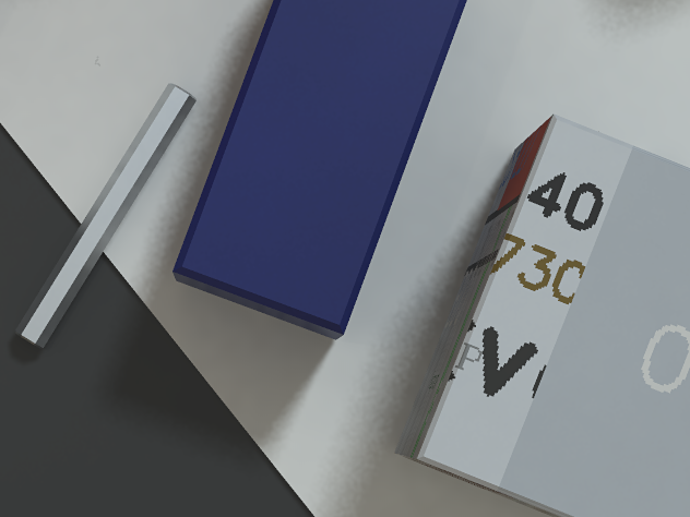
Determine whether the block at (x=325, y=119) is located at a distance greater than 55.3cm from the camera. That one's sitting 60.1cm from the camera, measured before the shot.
yes

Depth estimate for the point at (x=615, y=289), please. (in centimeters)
56.8cm

